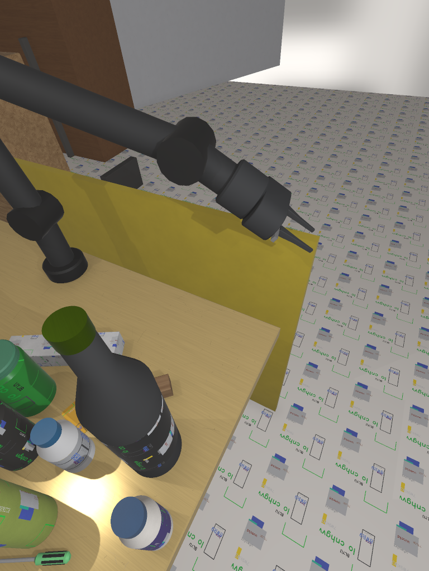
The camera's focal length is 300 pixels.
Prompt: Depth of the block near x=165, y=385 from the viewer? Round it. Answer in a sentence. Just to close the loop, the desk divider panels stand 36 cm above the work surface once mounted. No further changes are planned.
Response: The camera is 46 cm from the block near x=165, y=385.

